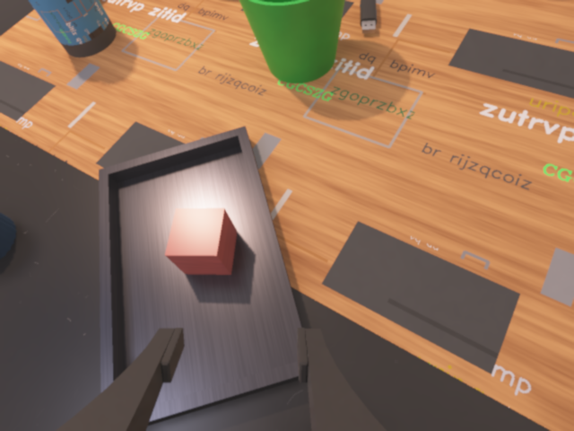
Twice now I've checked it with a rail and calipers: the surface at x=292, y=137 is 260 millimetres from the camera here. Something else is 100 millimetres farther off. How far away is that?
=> 360 millimetres
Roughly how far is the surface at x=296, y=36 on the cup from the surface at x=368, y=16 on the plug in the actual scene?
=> about 89 millimetres
